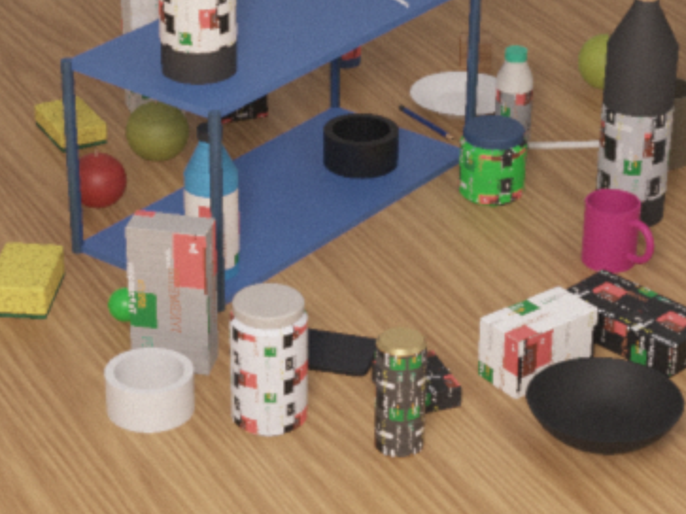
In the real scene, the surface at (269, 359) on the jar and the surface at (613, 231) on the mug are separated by 0.55 m, point to point.
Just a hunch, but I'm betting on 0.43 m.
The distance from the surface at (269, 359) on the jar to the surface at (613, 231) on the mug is 0.55 m.
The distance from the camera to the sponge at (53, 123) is 2.9 m.
